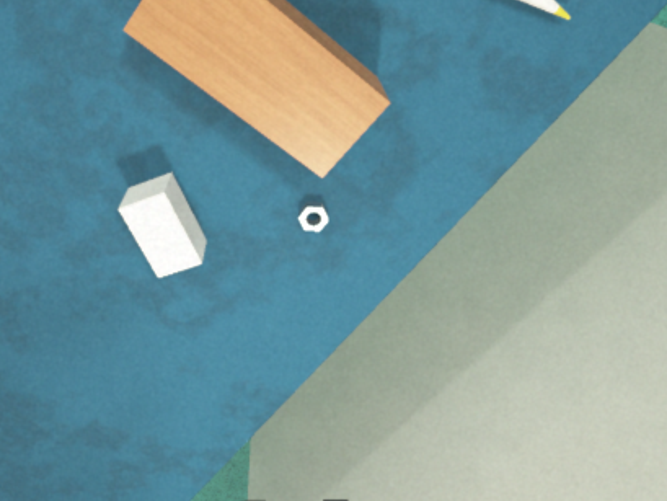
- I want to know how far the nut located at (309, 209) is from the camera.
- 37 cm
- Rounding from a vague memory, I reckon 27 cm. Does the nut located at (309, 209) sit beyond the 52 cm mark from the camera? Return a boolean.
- False
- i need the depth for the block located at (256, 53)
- 28.1 cm
